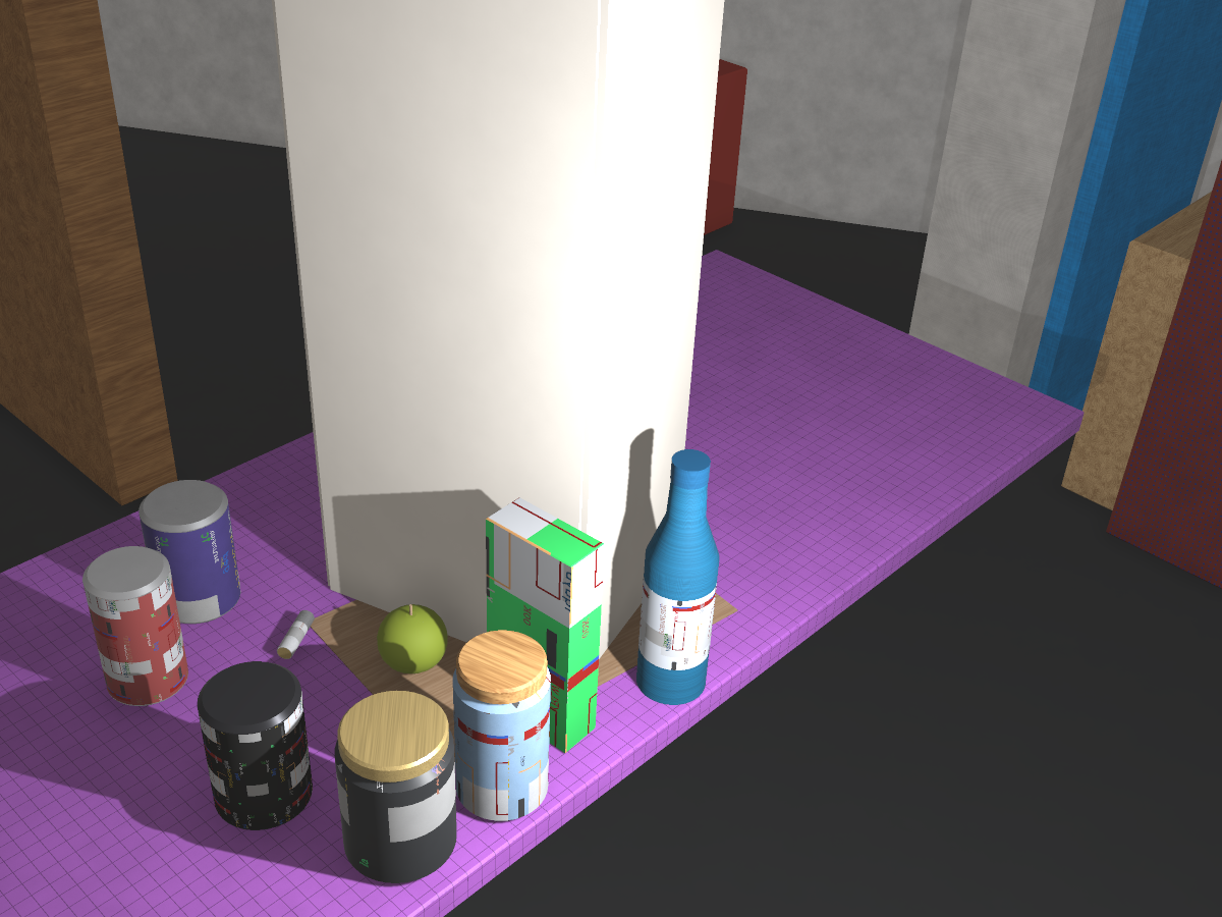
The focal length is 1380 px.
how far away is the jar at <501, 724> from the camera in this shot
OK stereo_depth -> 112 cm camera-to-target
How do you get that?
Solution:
Depth = 112.0 cm, as given
Answer: 112.0 cm
